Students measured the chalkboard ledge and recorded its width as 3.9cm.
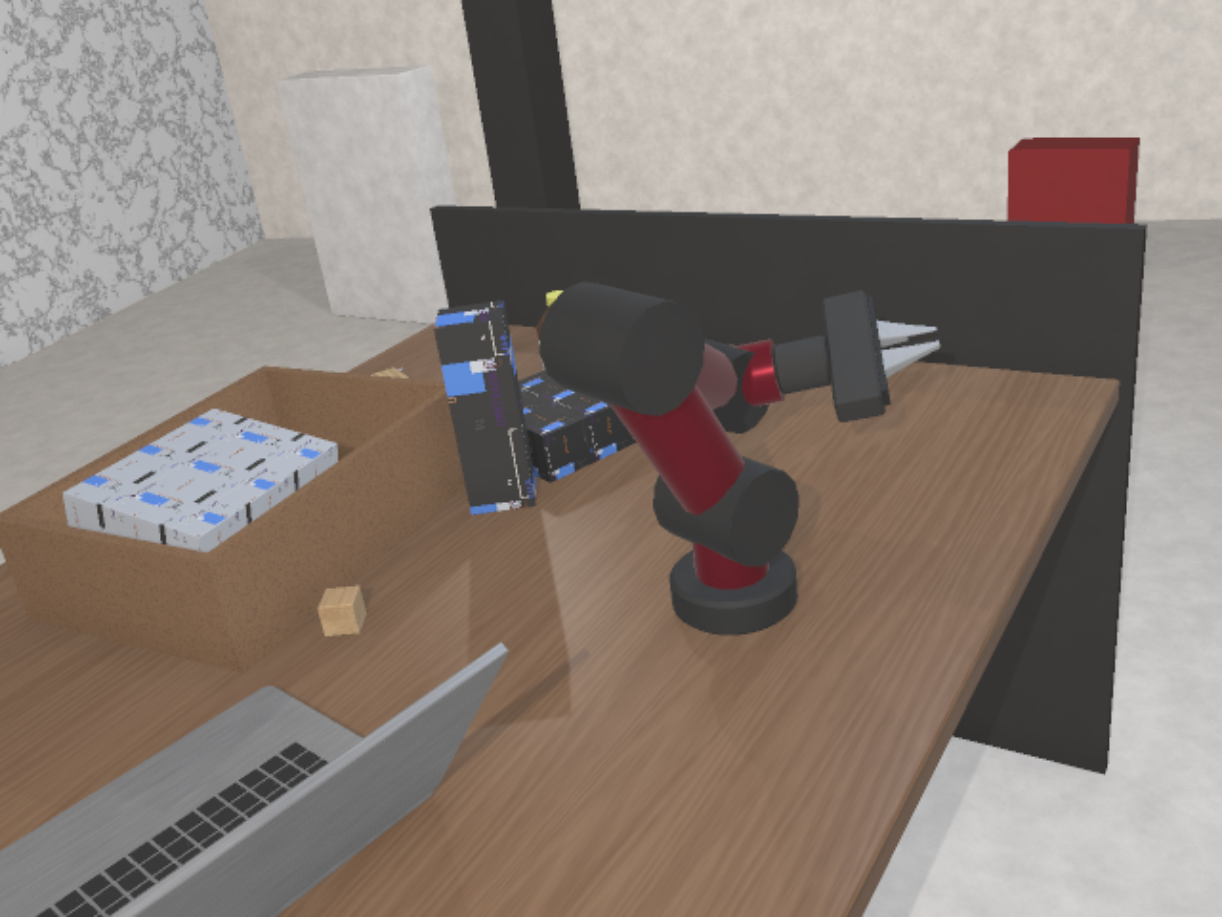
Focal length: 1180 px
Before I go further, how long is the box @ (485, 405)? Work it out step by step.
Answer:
Distance ≈ 127.5 cm
Endpoints: (467, 306), (502, 509)
Size in the image = √((502 - 467)² + (509 - 306)²) = 206 px
Real size = distance · size in the image / focal length = 127.5 · 206 / 1180 = 22.3 cm
